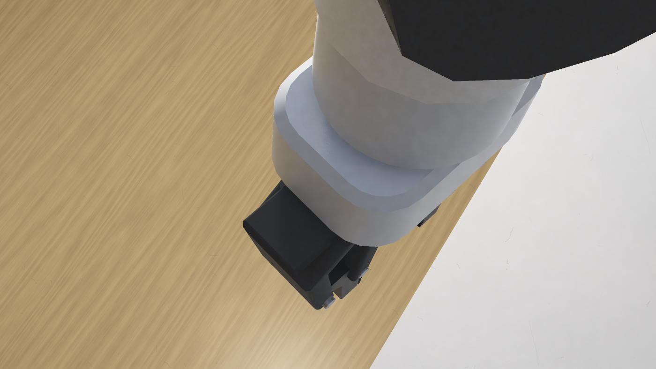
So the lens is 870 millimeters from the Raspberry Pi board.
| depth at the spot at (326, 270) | 279 millimeters. |
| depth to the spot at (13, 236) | 1312 millimeters. |
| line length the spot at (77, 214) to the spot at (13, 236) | 86 millimeters. |
